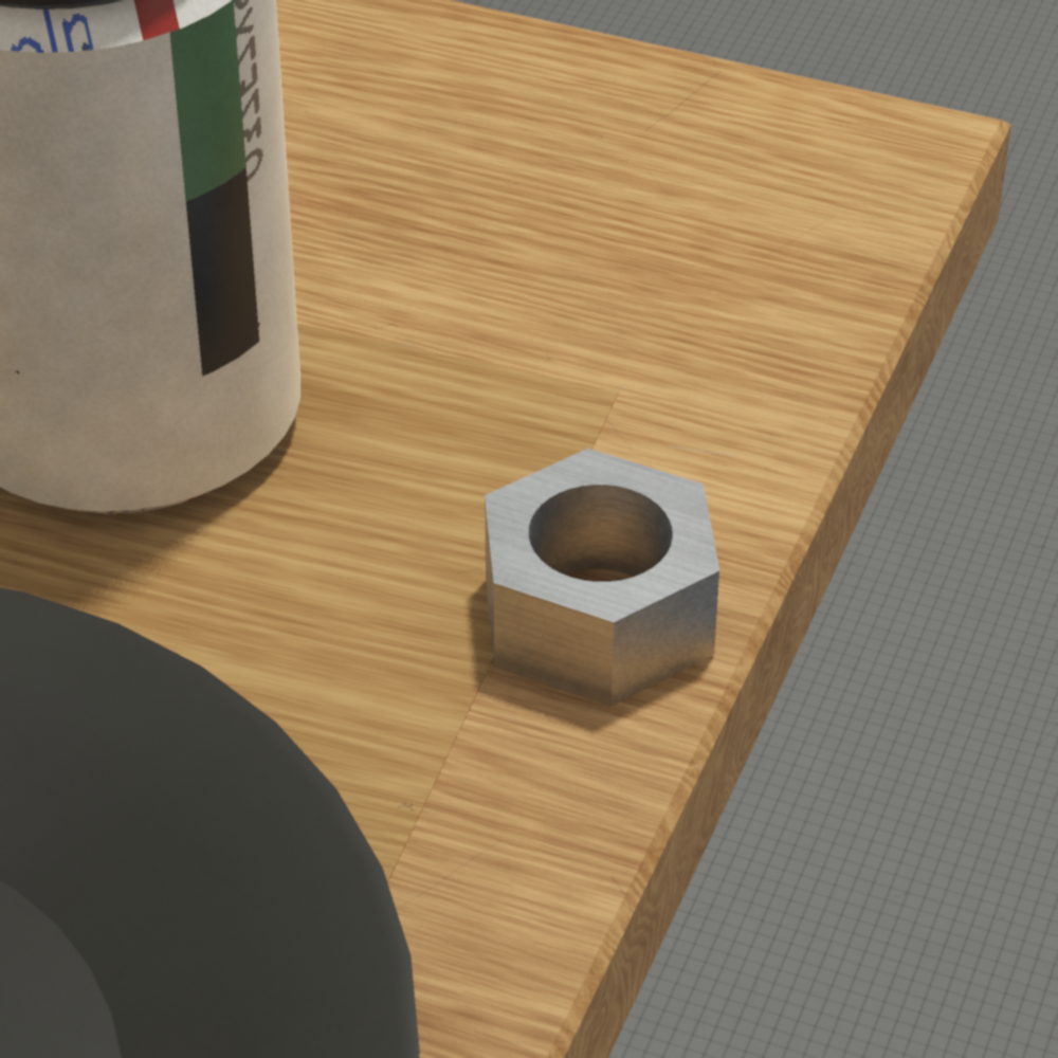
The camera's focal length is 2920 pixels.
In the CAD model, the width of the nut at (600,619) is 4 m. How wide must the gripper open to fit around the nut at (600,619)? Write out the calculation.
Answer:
4 m can't be right, so I'll go by the picture.
Distance from the camera: about 49.7 cm
Endpoints: (486, 579), (718, 574)
Size in pixels = sqrt((718 - 486)^2 + (579 - 574)^2) = 232 px
Physical size = distance from the camera * size in pixels / focal length = 49.7 * 232 / 2920 = 3.9 cm
